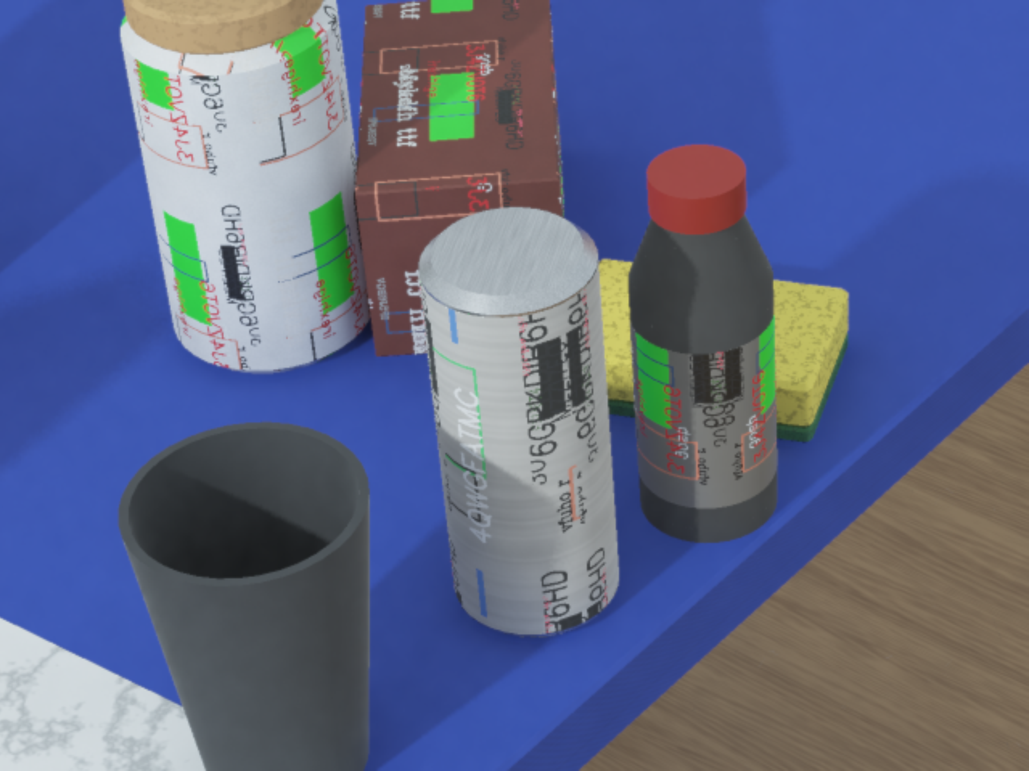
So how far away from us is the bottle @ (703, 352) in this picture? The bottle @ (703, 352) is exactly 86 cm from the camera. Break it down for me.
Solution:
Distance ≈ 86.0 cm (from the question)
Answer: 86.0 cm
